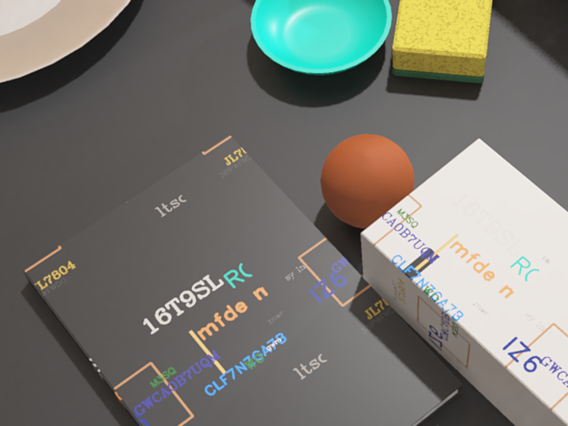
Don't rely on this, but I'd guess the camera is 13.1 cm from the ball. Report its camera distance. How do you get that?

Real size ≈ 5.5 cm
Opposite edges: (328, 206), (400, 148)
Size in pixels = sqrt((400 - 328)^2 + (206 - 148)^2) = 92 px
Focal length ≈ 1130 px
Depth = focal length * real size / size in pixels = 1130 * 5.5 / 92 = 67.6 cm
